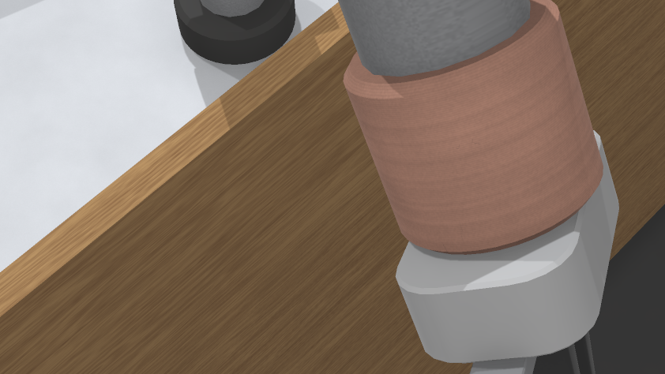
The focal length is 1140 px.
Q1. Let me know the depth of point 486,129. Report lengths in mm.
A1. 301 mm.

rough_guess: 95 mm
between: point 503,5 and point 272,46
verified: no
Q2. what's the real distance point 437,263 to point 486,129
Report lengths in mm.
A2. 46 mm.

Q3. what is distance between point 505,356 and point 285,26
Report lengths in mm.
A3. 519 mm.

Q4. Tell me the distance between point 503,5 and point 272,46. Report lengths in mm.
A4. 517 mm.

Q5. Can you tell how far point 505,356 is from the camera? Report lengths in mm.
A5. 319 mm.

